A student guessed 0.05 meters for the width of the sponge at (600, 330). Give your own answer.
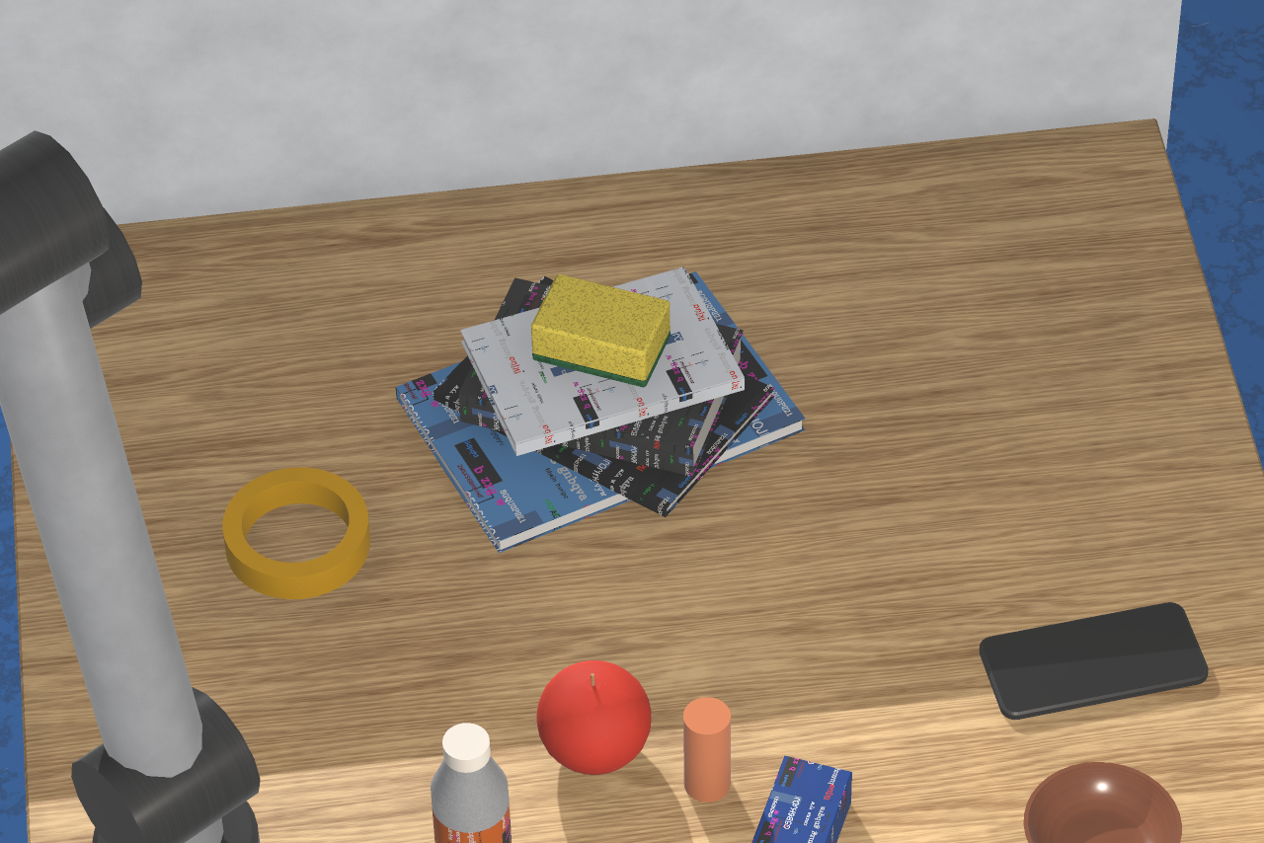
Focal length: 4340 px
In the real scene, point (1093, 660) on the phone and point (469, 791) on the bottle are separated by 0.48 meters, point to point.
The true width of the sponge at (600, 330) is 0.06 meters.
